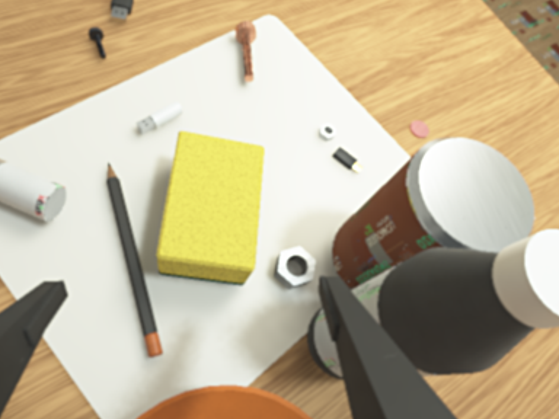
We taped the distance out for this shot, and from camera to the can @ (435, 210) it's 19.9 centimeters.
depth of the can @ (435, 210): 19.9 centimeters.
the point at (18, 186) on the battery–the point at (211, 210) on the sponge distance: 12.2 centimeters.
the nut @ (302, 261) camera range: 28.1 centimeters.
